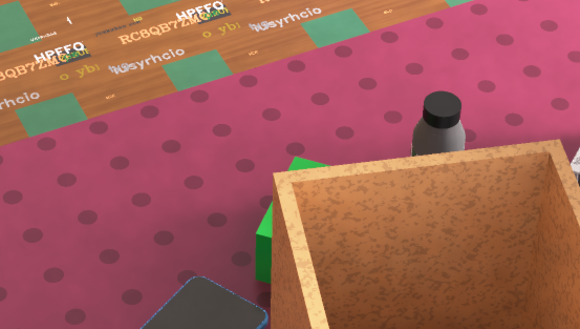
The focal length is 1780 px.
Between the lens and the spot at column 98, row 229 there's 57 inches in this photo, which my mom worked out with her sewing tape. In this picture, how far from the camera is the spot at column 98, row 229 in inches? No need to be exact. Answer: 57
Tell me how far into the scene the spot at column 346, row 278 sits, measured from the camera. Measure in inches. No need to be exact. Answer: 50
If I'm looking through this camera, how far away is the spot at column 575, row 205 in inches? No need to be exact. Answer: 46
